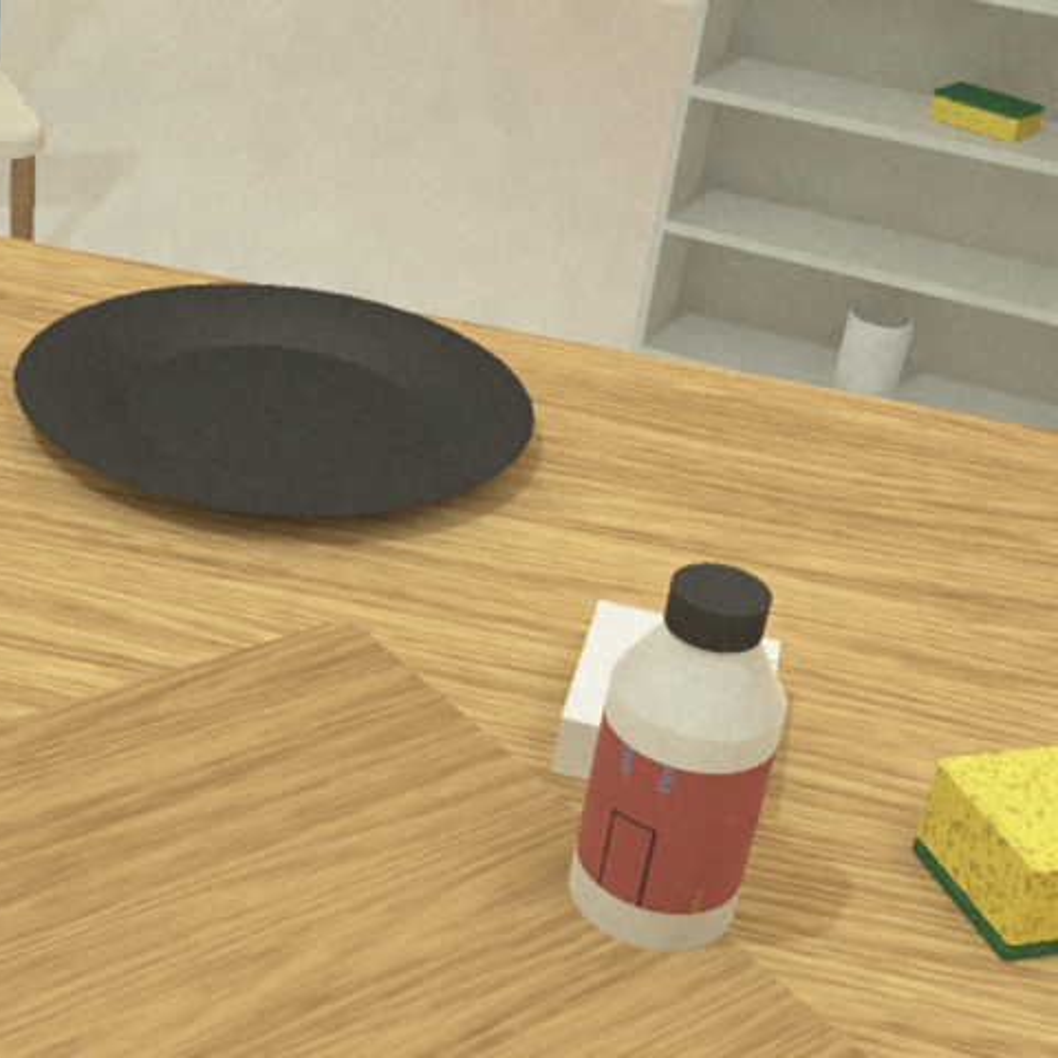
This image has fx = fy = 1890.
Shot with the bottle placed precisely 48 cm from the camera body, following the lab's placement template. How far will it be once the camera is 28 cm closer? 20 cm
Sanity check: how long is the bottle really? roughly 10.7 cm
